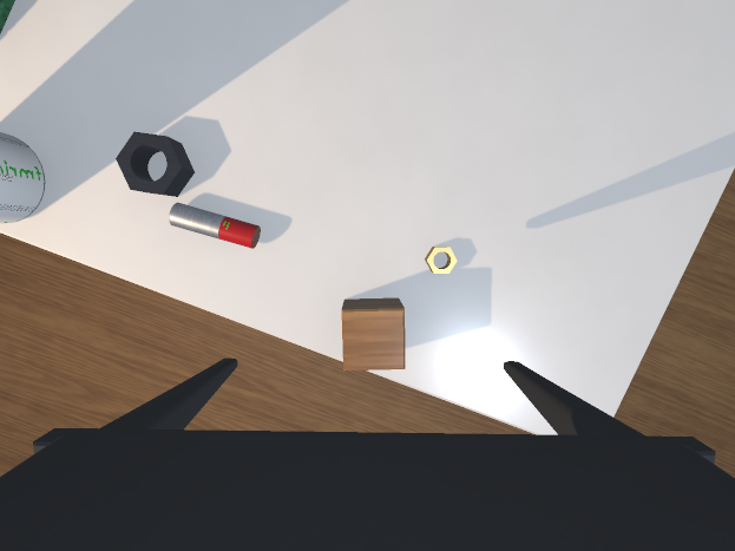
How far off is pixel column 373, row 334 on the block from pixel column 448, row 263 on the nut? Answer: Approximately 6.6 centimetres.
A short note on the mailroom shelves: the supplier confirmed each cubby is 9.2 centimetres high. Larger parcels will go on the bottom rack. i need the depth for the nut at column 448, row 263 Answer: Approximately 22.6 centimetres.
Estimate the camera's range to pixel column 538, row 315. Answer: Approximately 23.7 centimetres.
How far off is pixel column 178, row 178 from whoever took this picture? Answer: Approximately 21.2 centimetres.
